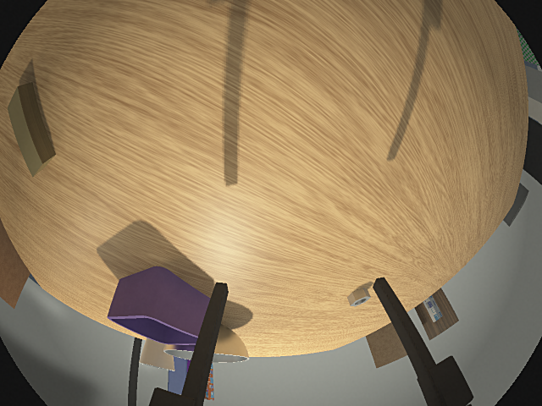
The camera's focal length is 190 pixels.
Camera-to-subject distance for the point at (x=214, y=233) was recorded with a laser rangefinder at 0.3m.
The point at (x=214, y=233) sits 0.3m from the camera.
